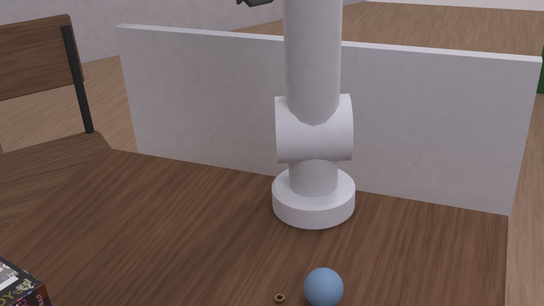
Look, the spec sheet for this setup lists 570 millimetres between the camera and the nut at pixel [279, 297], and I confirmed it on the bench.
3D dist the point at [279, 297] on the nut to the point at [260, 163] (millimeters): 342
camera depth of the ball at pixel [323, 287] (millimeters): 535
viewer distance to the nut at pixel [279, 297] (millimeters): 570
